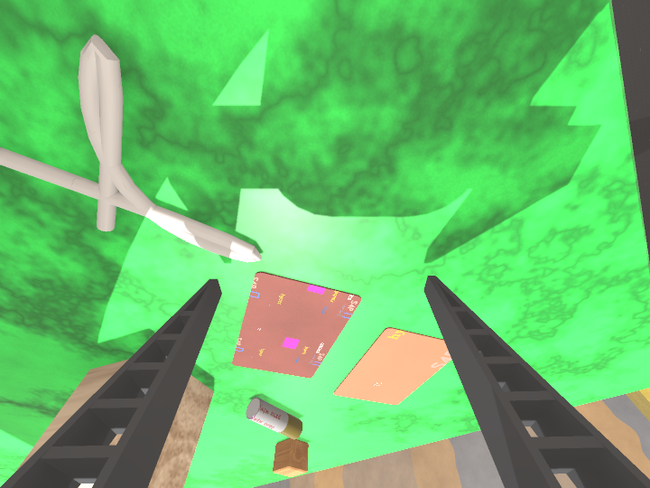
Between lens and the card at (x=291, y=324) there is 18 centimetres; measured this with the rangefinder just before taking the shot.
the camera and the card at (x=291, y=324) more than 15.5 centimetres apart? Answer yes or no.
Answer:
Yes
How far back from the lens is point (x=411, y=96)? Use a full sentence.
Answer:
The depth of point (x=411, y=96) is 9.9 centimetres.
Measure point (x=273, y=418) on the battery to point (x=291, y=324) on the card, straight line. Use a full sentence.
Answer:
The segment joining point (x=273, y=418) on the battery and point (x=291, y=324) on the card has a length of 12.6 centimetres.
